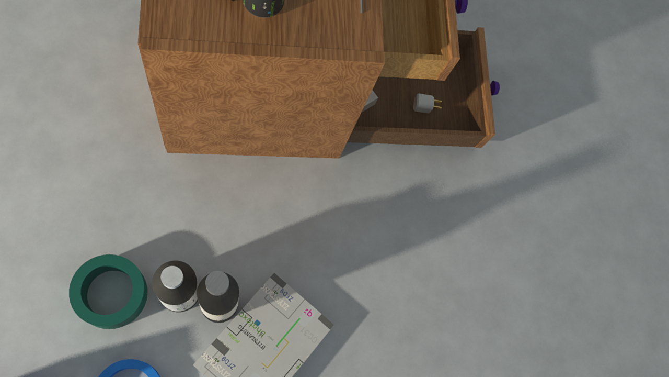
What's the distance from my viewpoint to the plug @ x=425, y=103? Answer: 115.8 cm
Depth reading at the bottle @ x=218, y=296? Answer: 84.8 cm
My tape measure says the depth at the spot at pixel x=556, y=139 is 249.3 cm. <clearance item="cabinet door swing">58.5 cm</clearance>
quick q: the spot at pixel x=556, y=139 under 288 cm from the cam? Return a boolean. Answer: True
